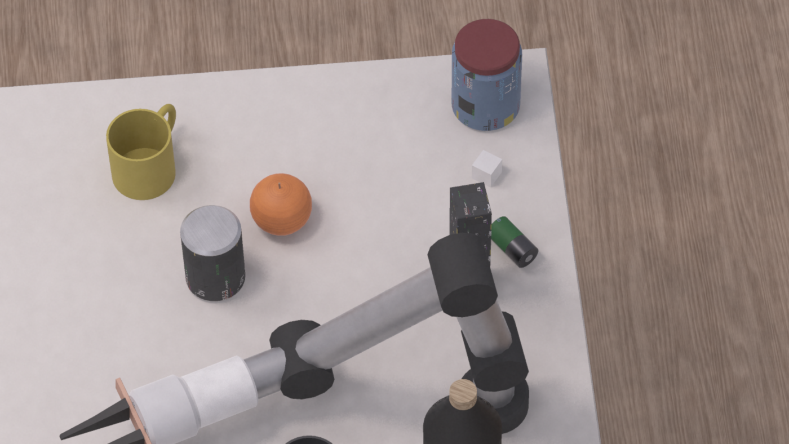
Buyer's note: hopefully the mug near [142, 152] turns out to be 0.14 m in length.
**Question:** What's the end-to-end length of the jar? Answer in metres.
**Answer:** ~0.15 m.

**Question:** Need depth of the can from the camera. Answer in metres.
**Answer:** ~3.78 m.

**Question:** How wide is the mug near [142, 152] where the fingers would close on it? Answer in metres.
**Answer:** ~0.08 m.

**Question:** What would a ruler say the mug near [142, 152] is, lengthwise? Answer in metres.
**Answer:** ~0.11 m.

